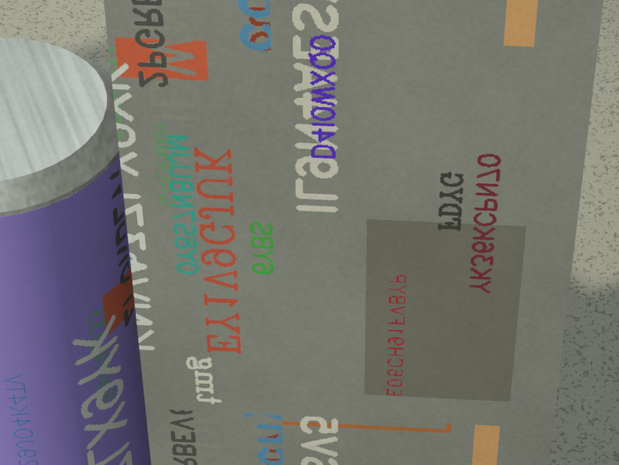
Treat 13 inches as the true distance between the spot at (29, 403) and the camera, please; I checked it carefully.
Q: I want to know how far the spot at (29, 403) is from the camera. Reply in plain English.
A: Measured from the camera, the spot at (29, 403) is 13 inches away.
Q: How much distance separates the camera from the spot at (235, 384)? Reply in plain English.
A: Relative to the camera, the spot at (235, 384) sits at a depth of 11.6 inches.
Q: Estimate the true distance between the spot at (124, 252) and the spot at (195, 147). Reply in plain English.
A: Measured in 3D, the distance from the spot at (124, 252) to the spot at (195, 147) is 2.7 inches.
